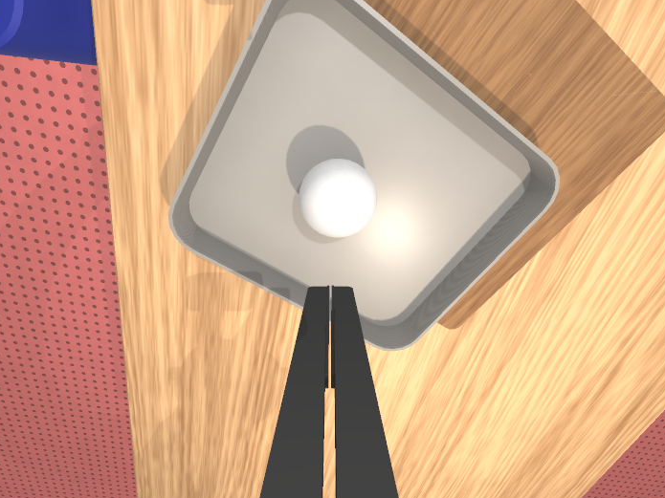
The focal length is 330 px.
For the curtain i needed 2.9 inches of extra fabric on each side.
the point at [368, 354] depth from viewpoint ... 14.5 inches
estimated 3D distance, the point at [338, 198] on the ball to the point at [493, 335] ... 10 inches
